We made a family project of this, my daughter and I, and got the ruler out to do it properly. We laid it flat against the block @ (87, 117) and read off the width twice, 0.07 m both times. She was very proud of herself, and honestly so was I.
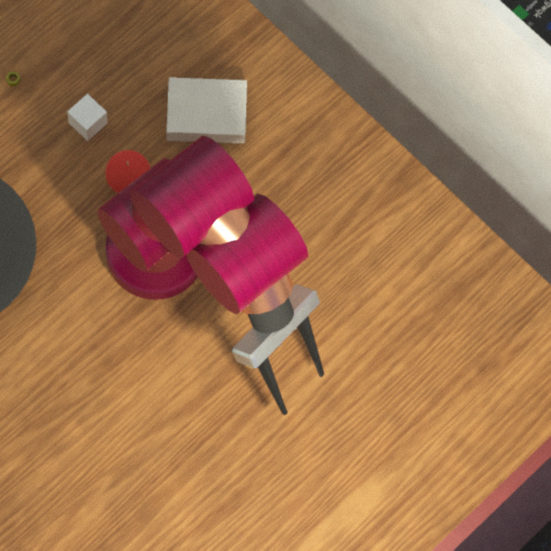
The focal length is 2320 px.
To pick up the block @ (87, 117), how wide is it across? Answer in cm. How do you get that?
True span = 7.0 cm (as stated)
Answer: 7.0 cm
